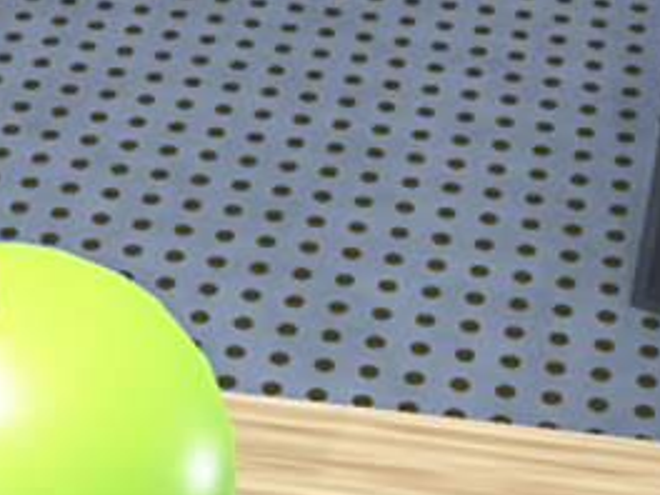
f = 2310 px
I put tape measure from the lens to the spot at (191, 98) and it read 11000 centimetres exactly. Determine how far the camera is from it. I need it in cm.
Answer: It looks closer to 276.7 centimetres, so I'd double-check that 11000 centimetres.
